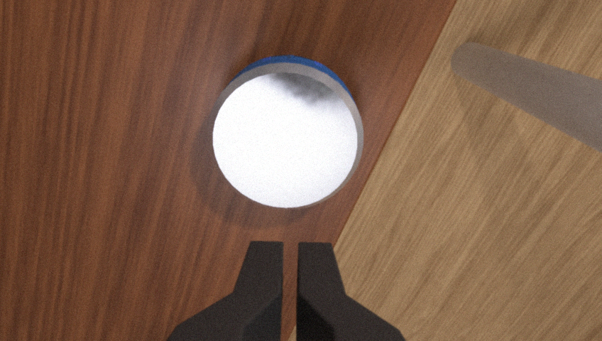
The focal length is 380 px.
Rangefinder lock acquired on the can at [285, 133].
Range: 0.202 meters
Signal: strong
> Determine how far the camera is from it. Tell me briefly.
From what you told me, 0.202 meters.
